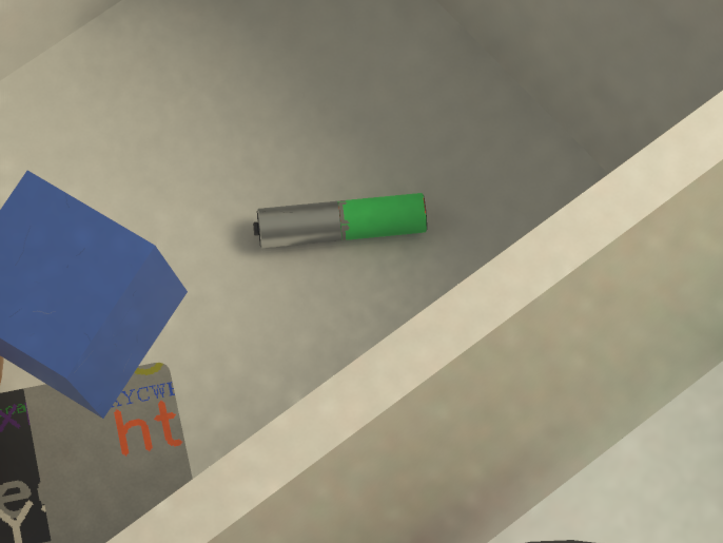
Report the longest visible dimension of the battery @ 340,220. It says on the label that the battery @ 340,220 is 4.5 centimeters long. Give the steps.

True size ≈ 4.5 cm (as stated)
There's nothing to calculate: the length is 4.5 cm.
